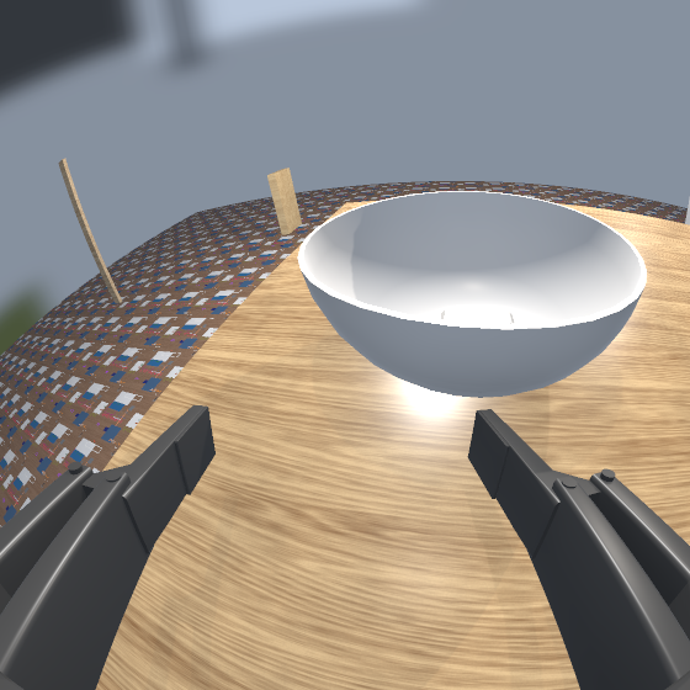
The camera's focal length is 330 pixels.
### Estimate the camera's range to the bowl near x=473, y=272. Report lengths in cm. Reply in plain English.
24.9 centimetres.

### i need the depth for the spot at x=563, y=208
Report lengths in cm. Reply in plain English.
Somewhere near 18.8 centimetres.

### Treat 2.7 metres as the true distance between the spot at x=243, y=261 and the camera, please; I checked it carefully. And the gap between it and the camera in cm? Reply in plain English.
I'll go with the given 270 centimetres.

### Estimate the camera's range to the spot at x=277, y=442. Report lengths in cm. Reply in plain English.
18.1 centimetres from the camera.

